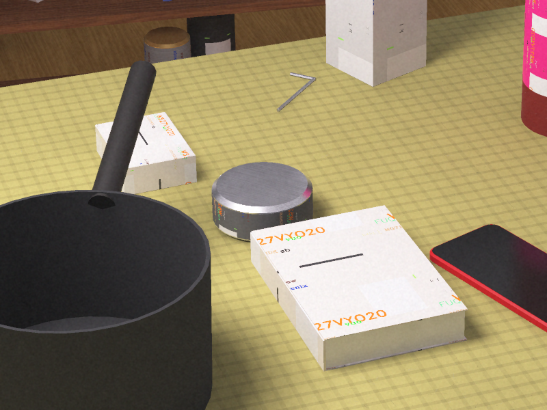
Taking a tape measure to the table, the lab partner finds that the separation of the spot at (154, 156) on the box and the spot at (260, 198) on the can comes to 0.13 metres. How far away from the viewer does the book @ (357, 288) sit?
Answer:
Roughly 1.68 metres.
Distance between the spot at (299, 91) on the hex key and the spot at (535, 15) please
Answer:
Roughly 0.25 metres.
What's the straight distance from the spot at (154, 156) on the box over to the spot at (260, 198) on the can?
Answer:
0.13 metres.
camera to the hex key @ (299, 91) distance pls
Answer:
Roughly 2.03 metres.
